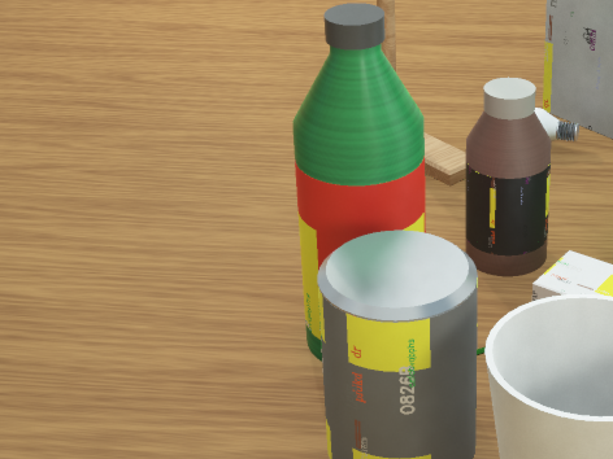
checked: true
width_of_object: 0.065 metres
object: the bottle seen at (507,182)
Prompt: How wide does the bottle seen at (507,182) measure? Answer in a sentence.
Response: I'll go with the given 0.065 metres.

